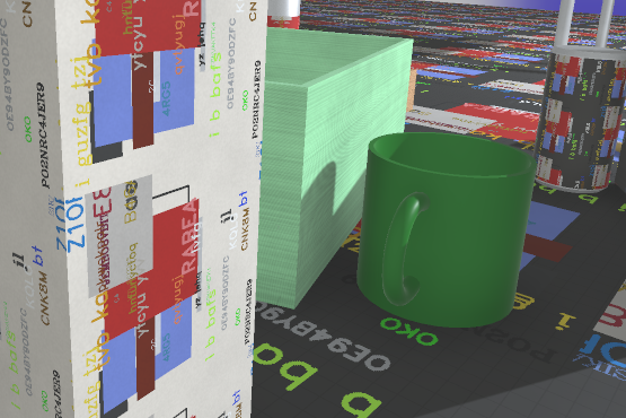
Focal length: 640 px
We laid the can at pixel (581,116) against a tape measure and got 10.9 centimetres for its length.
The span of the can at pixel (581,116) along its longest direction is 10.9 centimetres.
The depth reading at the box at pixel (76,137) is 12.2 centimetres.
